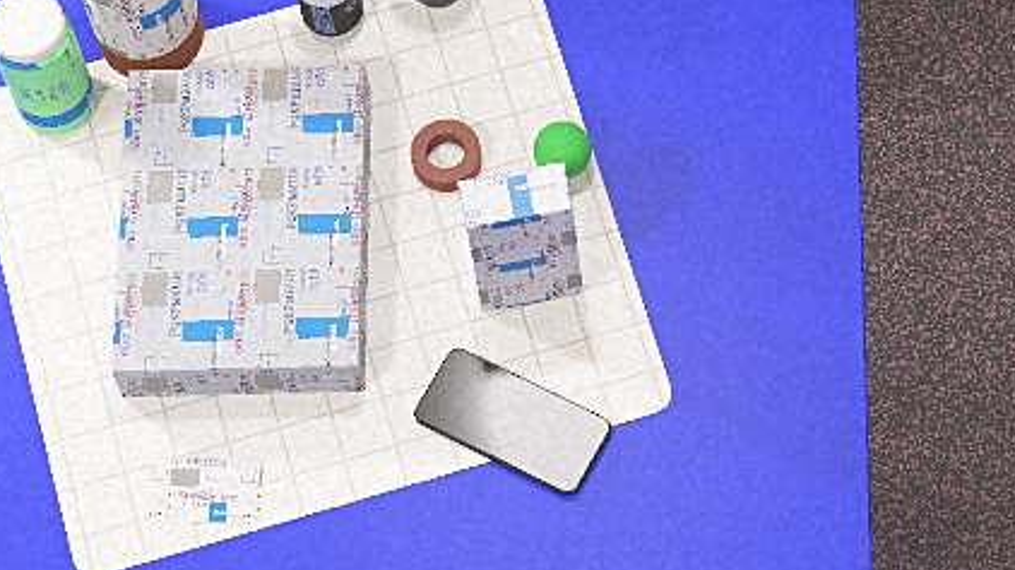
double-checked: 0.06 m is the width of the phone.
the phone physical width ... 0.06 m
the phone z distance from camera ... 2.41 m
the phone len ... 0.12 m
